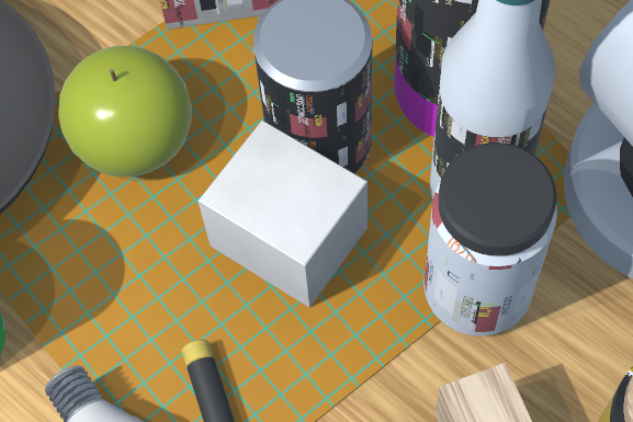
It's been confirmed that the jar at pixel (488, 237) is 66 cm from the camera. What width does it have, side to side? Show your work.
Distance from the camera = 66.0 cm (as stated)
Edges: (430, 229), (547, 248)
Size in pixels = sqrt((547 - 430)^2 + (248 - 229)^2) = 119 px
Focal length: about 1260 px
Real size = distance from the camera * size in pixels / focal length = 66.0 * 119 / 1260 = 6.2 cm
